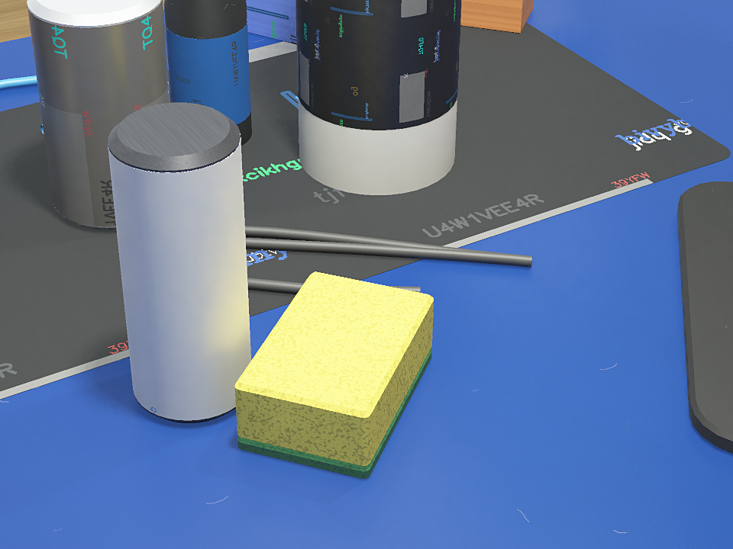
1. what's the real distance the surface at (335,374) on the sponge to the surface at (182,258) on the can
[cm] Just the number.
8
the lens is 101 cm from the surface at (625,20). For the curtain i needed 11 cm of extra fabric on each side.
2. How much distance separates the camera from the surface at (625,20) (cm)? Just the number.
101
